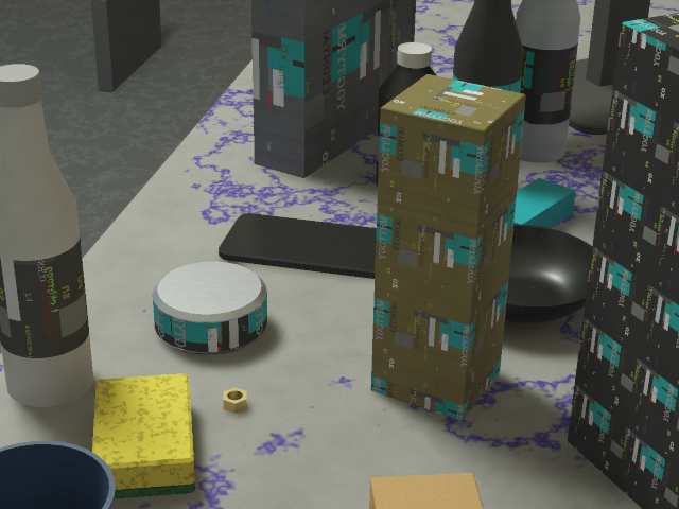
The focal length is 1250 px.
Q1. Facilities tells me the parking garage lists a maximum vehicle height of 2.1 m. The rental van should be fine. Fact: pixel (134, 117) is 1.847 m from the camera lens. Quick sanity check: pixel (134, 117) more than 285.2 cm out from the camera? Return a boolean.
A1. false

